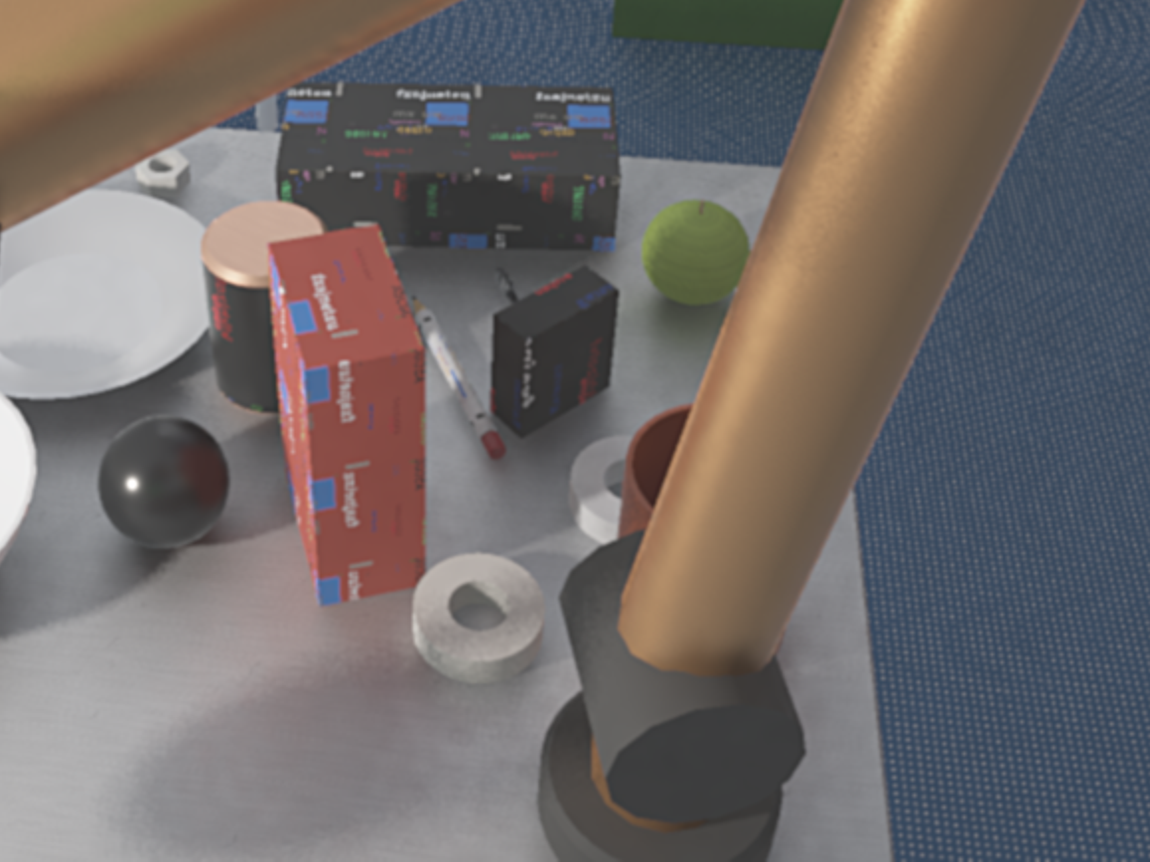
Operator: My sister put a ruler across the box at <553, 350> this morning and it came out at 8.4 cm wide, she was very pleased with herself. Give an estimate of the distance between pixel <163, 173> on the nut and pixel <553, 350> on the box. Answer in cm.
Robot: around 33.9 cm
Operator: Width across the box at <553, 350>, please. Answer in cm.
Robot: 8.4 cm
